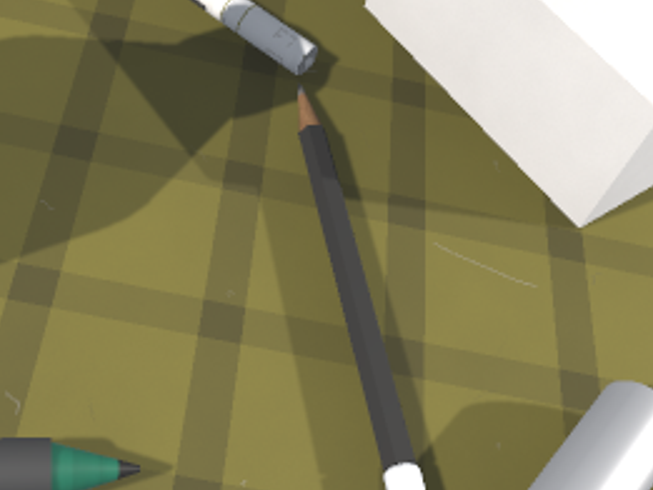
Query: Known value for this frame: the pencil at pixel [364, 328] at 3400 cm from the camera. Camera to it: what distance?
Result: About 27 cm, going by the photo. Is 3400 cm a typo?
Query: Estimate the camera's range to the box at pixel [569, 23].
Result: Approximately 28 cm.
